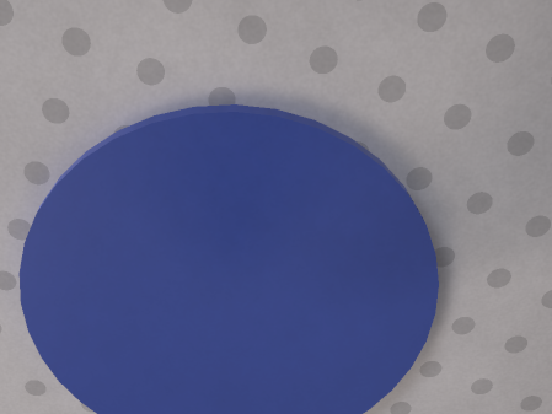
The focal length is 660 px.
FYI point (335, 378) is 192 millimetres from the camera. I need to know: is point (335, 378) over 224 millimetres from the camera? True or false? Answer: false
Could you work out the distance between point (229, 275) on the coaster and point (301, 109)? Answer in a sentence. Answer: The distance from point (229, 275) on the coaster to point (301, 109) is 47 millimetres.
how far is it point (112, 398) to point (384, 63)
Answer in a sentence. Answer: Taking depth into account, point (112, 398) and point (384, 63) are 121 millimetres apart.
